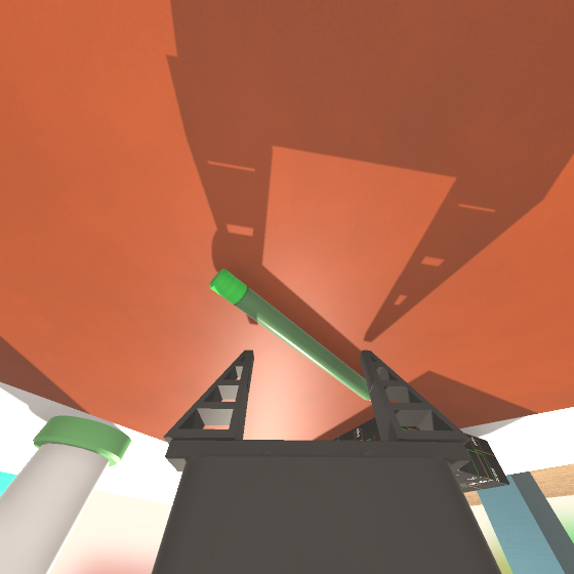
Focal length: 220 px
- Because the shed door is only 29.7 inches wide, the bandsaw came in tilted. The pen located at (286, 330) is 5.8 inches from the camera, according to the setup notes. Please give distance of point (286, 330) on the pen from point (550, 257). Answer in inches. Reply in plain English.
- It comes to 5.8 inches.
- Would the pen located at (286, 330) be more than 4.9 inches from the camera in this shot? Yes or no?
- Yes.
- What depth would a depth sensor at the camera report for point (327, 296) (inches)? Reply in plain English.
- The depth is 5.6 inches.
